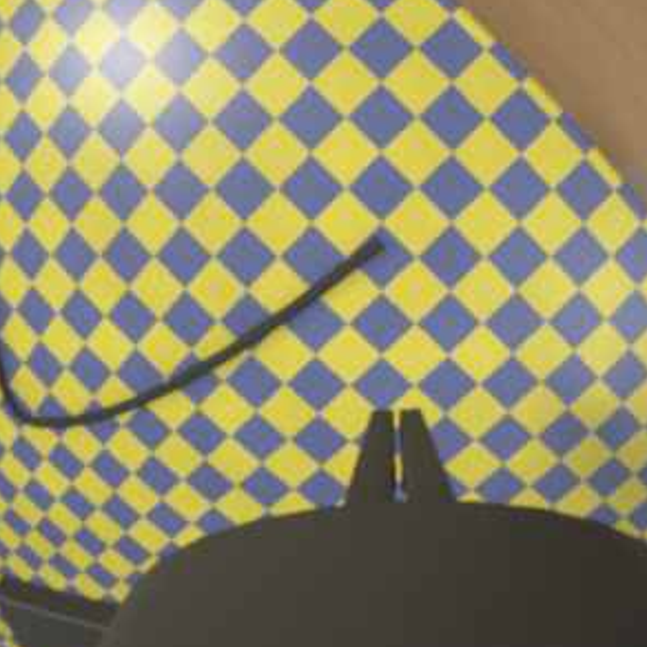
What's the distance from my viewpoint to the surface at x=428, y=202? 216mm.
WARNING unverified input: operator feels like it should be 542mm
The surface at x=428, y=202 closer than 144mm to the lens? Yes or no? No.
